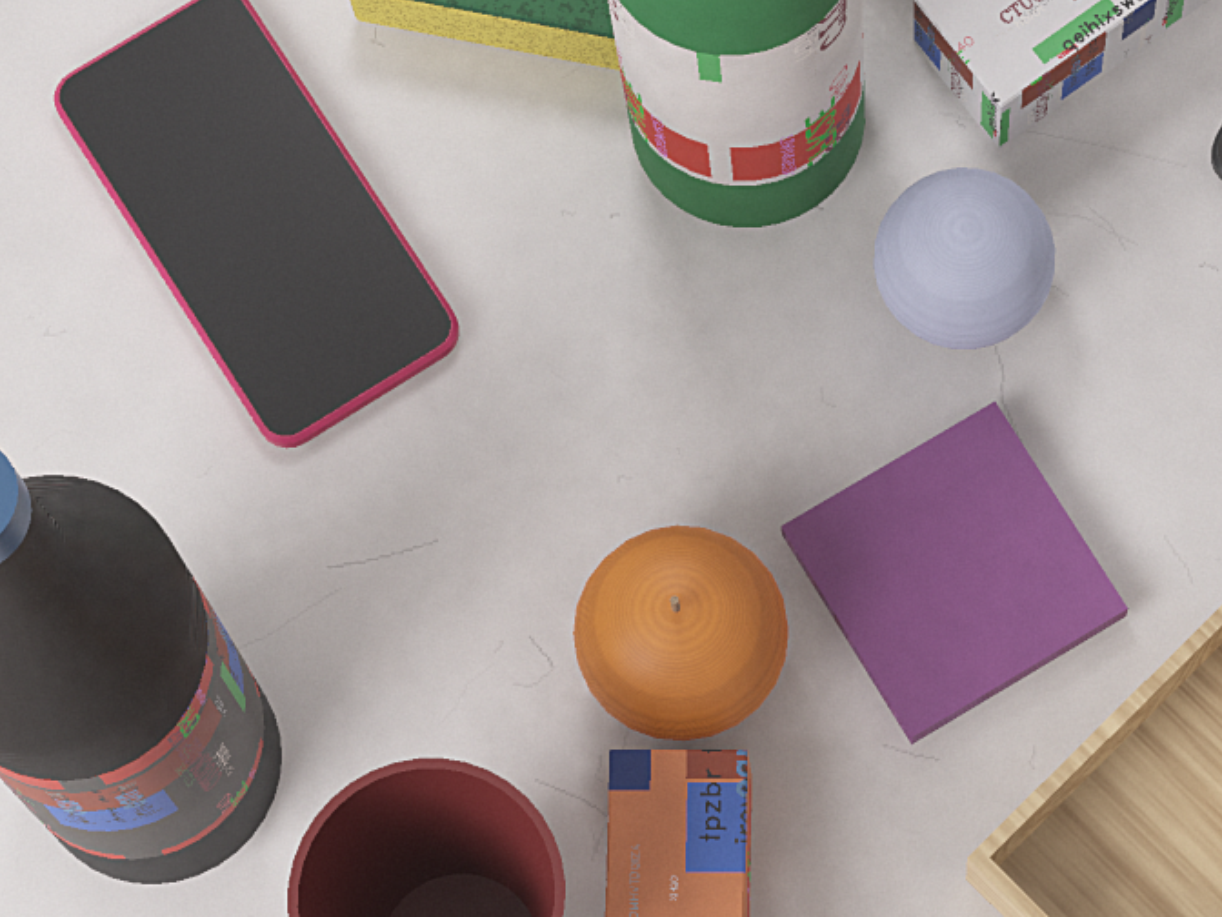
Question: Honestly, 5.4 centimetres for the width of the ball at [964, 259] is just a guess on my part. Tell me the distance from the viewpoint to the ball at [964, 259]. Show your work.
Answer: Real size: about 5.5 cm
Edges: (875, 258), (1053, 258)
Size in the image = 1053 - 875 = 178 px
Focal length: about 4360 px
Depth = focal length * real size / size in the image = 4360 * 5.5 / 178 = 134.7 cm
